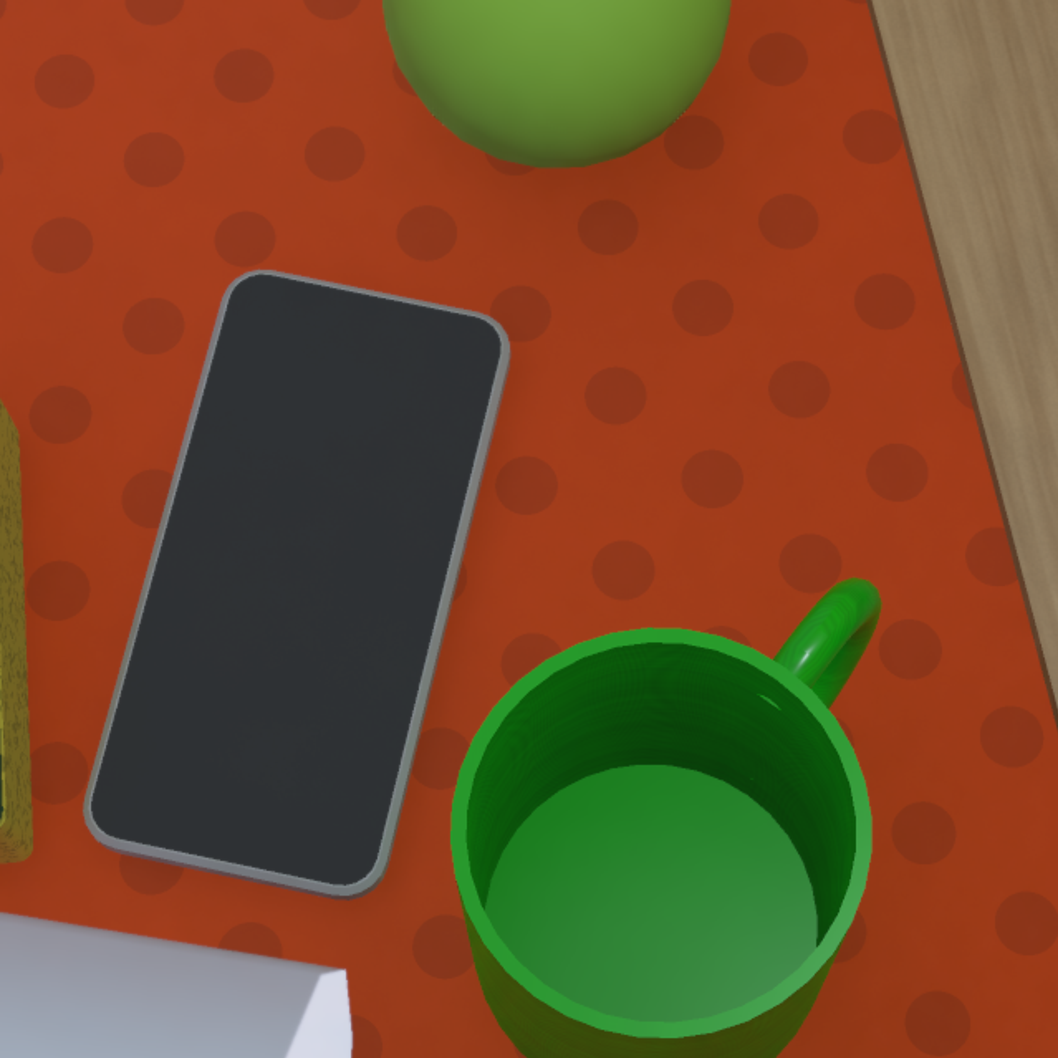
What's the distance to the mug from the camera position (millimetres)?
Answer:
~615 millimetres
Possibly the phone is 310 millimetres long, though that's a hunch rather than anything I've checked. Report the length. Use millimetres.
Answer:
~144 millimetres
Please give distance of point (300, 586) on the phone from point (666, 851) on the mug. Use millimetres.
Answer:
~104 millimetres
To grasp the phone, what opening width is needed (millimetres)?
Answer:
~70 millimetres
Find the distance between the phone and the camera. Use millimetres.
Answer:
~625 millimetres
